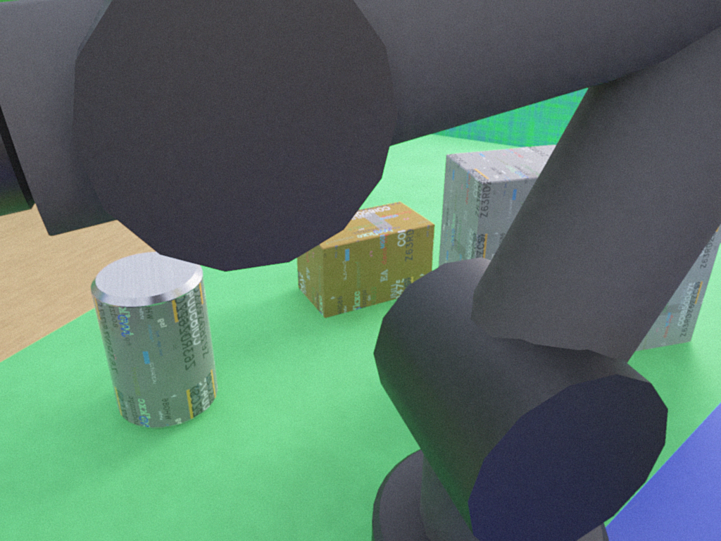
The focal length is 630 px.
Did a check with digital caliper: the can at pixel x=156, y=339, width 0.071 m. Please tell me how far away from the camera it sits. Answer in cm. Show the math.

Actual size = 7.1 cm, as given
Opposite edges: (104, 347), (210, 333)
Size in pixels = √((210 - 104)² + (347 - 333)²) = 107 px
Depth = focal length · actual size / size in pixels = 630 · 7.1 / 107 = 41.8 cm
